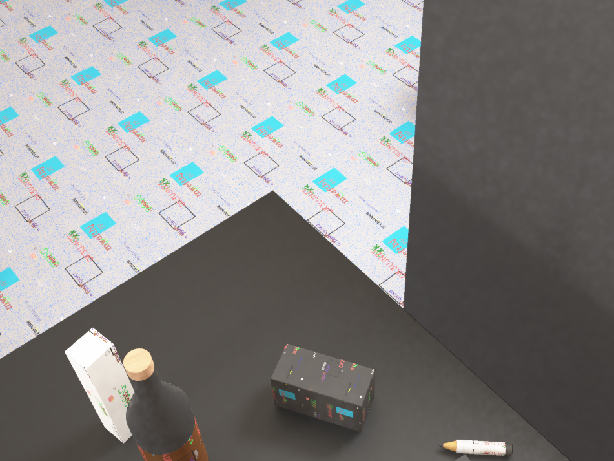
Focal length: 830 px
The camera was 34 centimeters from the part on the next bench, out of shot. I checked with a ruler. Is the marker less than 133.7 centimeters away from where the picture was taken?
Yes

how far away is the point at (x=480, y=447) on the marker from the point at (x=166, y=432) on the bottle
Approx. 42.8 centimeters

